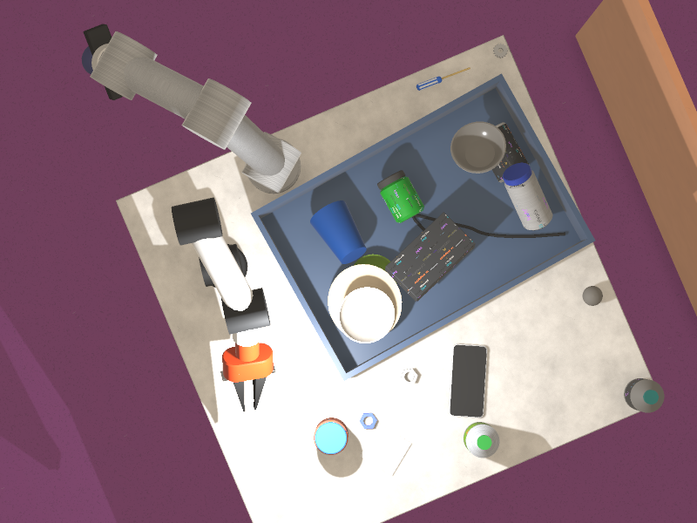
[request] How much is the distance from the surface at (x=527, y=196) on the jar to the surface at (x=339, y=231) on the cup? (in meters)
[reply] about 0.4 m
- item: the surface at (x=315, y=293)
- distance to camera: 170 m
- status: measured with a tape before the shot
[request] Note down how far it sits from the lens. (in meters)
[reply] That 170 m doesn't fit this picture. I'd estimate 4.11 m.
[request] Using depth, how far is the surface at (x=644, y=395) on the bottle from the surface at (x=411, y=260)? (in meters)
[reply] about 0.56 m
